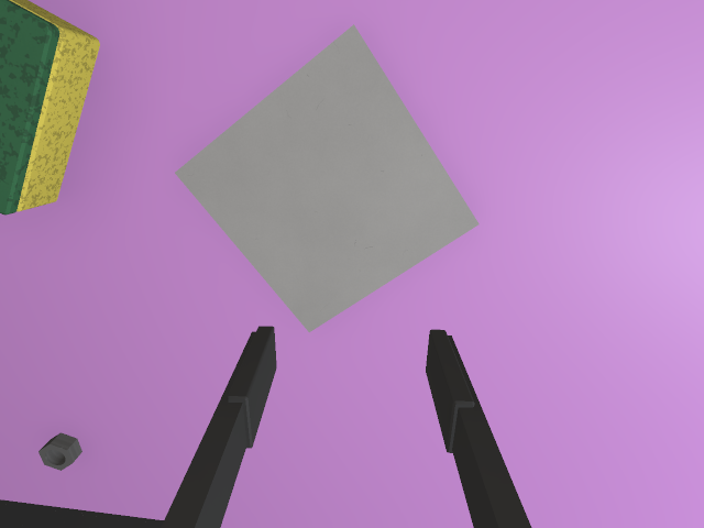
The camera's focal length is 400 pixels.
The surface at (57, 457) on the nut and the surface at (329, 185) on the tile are 257 millimeters apart.
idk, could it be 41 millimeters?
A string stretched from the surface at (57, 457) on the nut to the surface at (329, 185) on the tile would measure 257 millimeters.
